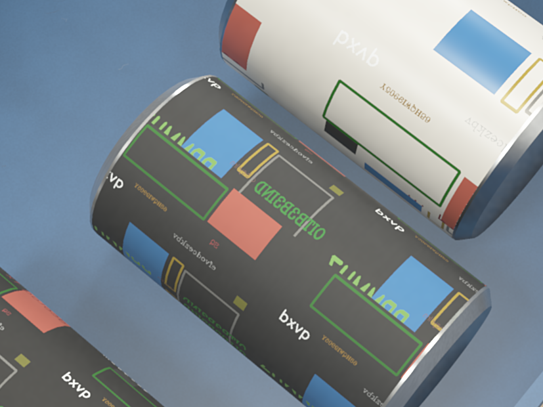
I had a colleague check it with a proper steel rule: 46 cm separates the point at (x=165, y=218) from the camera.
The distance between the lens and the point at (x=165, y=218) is 46 cm.
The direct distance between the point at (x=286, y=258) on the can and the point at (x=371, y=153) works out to 6 cm.
